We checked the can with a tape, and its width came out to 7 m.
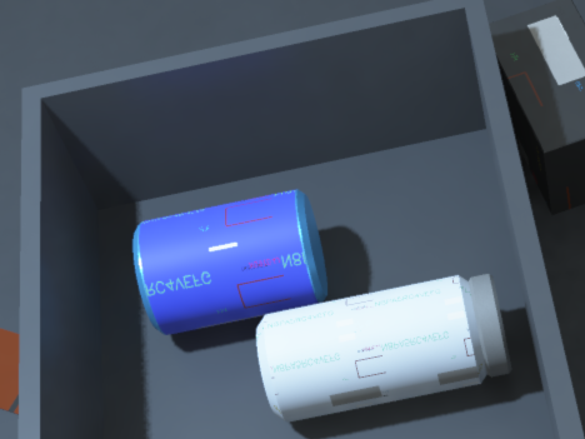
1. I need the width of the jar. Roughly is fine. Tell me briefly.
It measures about 7 centimetres.
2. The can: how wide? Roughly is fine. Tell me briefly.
About 7 centimetres, going by the photo. Is 7 m a typo?
